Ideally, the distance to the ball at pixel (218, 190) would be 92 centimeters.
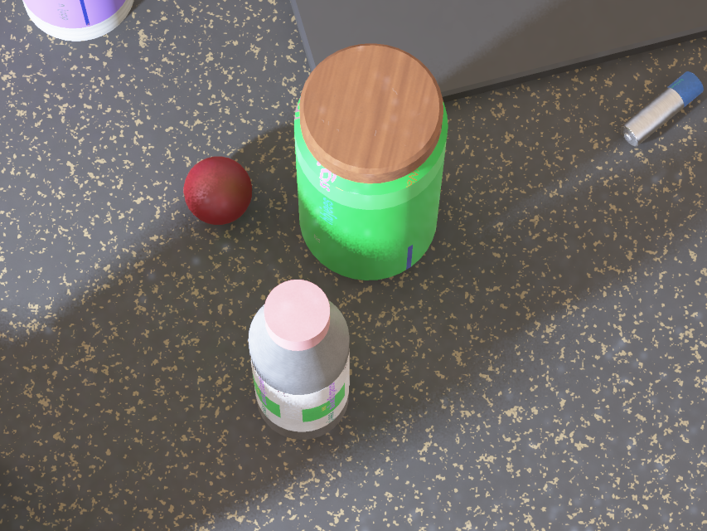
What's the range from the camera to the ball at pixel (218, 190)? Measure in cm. 102.4
